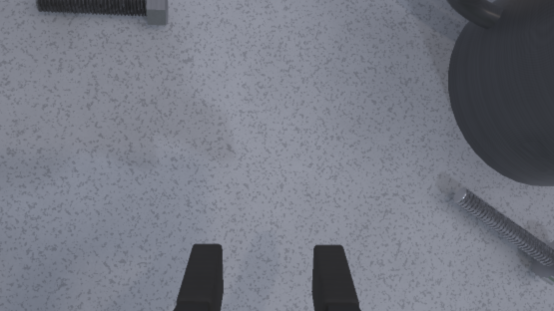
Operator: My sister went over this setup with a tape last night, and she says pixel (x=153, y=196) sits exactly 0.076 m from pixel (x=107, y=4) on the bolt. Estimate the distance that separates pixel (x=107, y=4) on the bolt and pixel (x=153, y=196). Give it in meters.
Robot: 0.076 m
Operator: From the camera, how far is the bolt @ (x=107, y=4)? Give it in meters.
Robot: Roughly 0.179 m
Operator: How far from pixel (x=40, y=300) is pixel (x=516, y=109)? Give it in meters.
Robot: Roughly 0.19 m
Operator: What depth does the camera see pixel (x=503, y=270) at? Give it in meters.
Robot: Roughly 0.21 m
